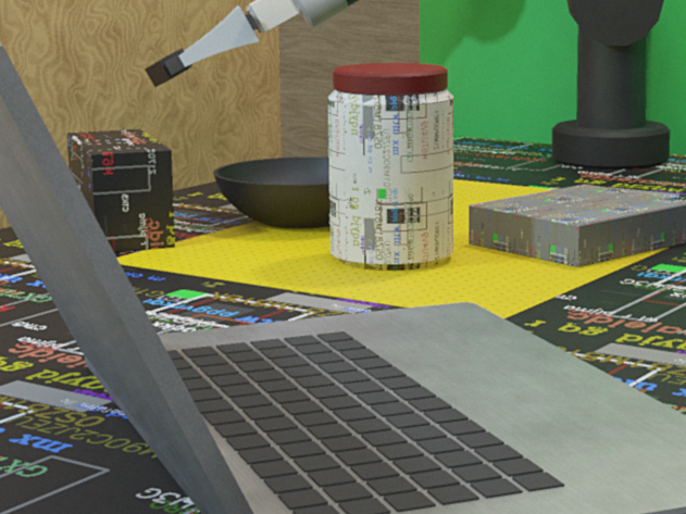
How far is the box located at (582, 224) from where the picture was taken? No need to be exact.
110 cm

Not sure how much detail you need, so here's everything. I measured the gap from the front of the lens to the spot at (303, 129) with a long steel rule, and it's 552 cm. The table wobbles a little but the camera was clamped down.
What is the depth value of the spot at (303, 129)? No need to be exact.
552 cm

